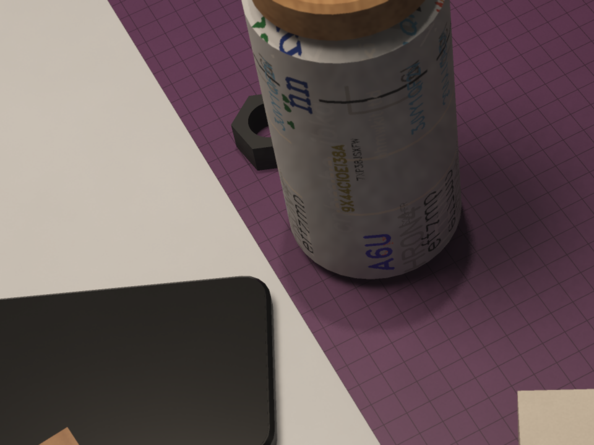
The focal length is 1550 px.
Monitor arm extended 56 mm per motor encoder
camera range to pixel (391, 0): 433 mm
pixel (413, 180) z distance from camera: 498 mm
